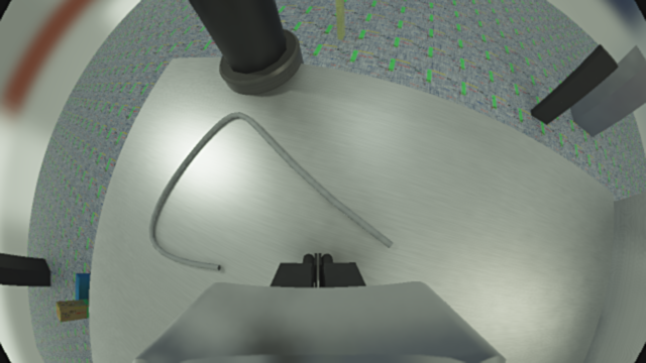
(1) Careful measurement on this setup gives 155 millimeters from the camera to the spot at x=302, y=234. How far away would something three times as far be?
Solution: 465 millimeters.
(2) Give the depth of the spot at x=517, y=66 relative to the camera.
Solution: About 998 millimeters.
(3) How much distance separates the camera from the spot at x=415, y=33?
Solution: About 1095 millimeters.
